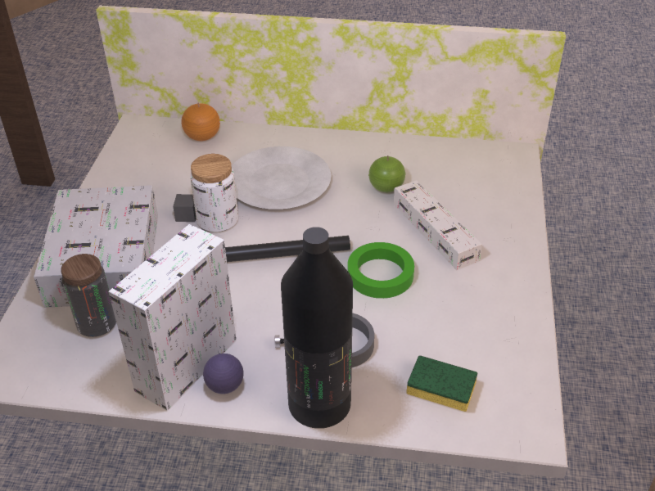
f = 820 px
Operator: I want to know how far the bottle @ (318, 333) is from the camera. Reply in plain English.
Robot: The bottle @ (318, 333) sits about 99.6 centimetres away.
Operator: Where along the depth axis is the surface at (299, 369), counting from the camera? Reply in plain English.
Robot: 105.2 centimetres from the camera.
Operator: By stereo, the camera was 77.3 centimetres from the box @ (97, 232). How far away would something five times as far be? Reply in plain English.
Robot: That would be 386.5 centimetres.
